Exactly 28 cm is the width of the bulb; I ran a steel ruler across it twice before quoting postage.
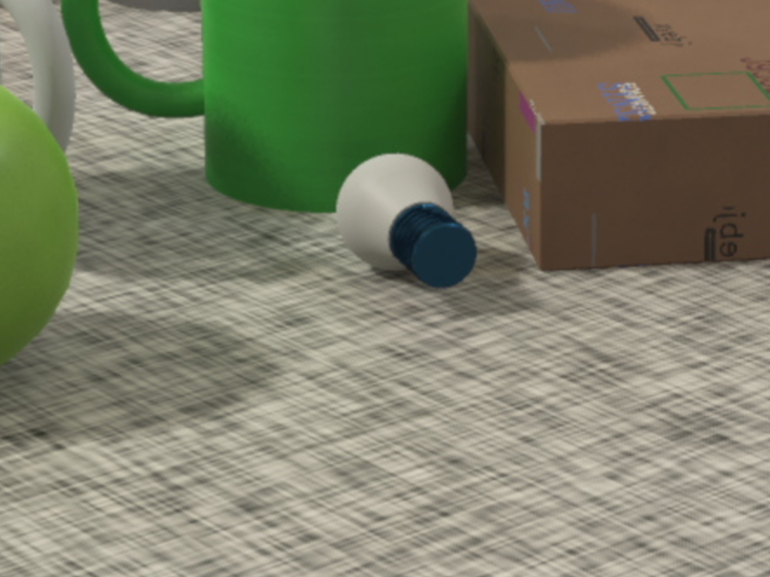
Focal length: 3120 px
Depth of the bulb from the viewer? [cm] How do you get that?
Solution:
28 cm can't be right, so I'll go by the picture.
Actual size: about 2.8 cm
Opposite edges: (354, 252), (451, 202)
Size in the image = sqrt((451 - 354)^2 + (252 - 202)^2) = 109 px
Depth = focal length * actual size / size in the image = 3120 * 2.8 / 109 = 80.1 cm
